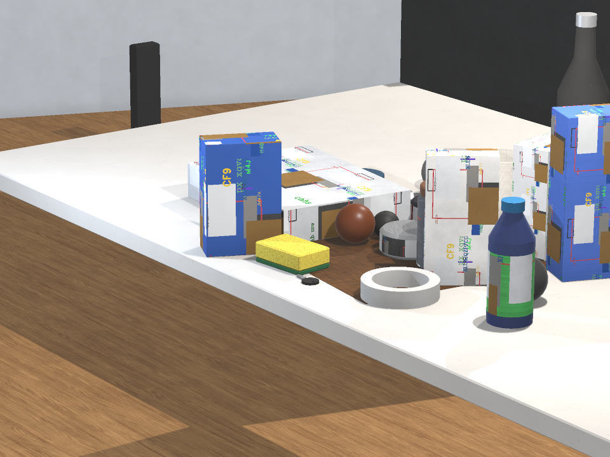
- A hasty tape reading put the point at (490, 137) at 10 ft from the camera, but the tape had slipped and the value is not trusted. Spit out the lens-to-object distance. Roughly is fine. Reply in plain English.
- About 12 ft from the camera.
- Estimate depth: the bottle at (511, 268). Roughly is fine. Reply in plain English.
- The depth is 9 ft.
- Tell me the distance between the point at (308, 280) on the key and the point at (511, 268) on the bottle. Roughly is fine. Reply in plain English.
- Looks like 1 ft.
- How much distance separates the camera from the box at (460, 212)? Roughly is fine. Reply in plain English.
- The depth is 10 ft.
